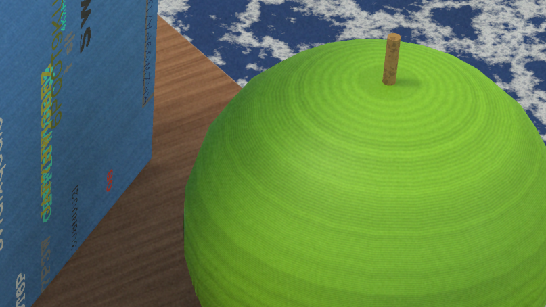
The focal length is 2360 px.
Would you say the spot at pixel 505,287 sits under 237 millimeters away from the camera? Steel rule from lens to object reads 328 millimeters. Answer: no
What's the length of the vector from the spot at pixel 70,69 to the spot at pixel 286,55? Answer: It comes to 1274 millimeters.
